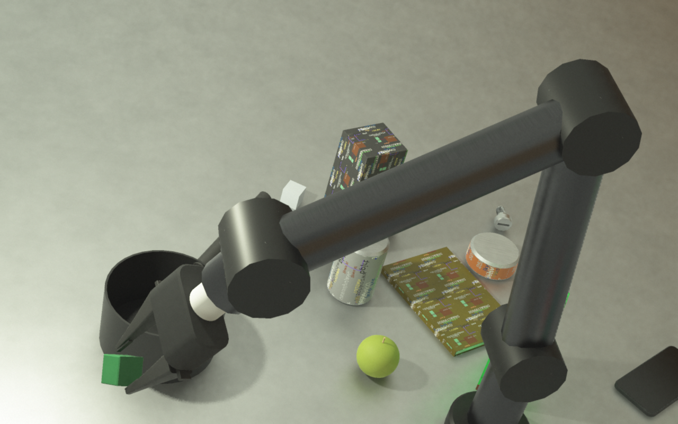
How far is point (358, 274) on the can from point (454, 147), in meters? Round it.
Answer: roughly 0.5 metres
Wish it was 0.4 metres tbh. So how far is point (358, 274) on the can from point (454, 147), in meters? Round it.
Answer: roughly 0.5 metres
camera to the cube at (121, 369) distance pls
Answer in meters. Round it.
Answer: roughly 1.6 metres
